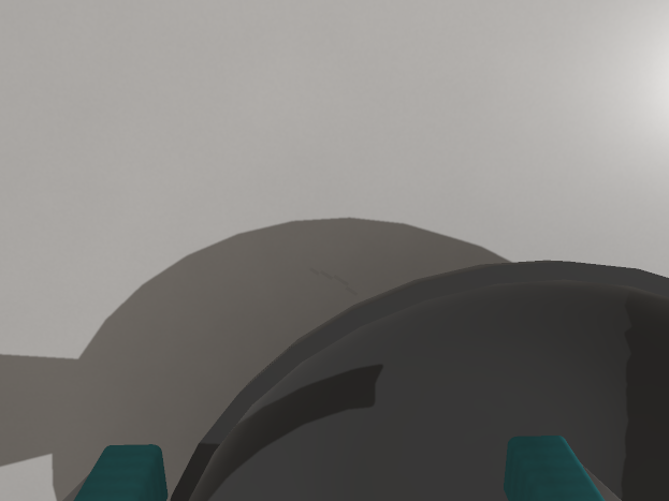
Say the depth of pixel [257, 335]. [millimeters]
120
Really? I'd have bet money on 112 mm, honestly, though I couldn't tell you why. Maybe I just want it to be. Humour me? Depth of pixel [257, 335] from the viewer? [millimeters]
120
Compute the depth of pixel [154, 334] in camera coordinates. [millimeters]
118
